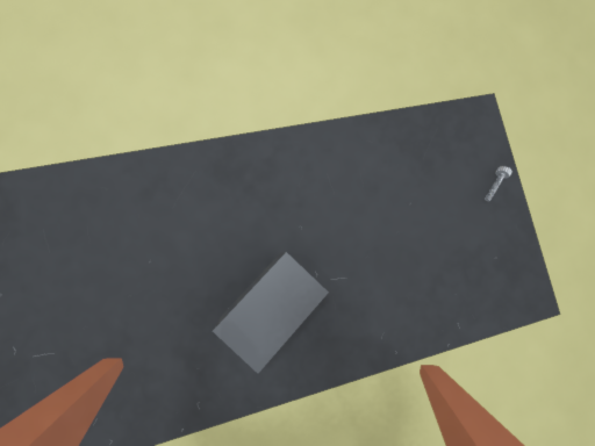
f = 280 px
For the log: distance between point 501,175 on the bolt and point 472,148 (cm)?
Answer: 3.8
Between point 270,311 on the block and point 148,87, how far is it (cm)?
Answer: 21.2
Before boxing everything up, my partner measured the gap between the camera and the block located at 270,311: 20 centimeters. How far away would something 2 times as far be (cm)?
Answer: 40
